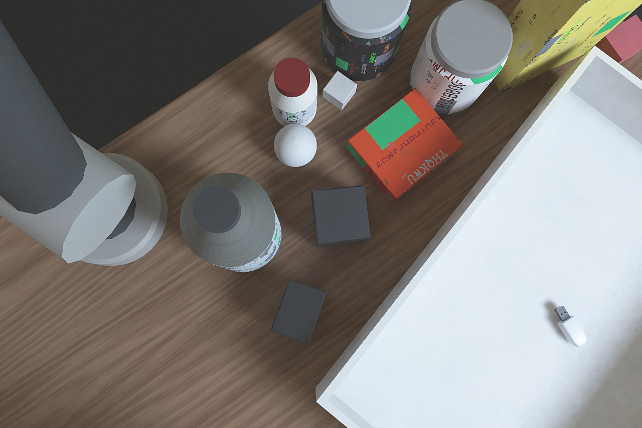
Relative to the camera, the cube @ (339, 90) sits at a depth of 57.4cm.
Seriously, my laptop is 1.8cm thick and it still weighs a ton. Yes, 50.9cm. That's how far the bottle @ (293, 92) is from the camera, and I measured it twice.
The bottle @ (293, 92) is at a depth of 50.9cm.
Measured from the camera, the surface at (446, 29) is 49.5cm away.
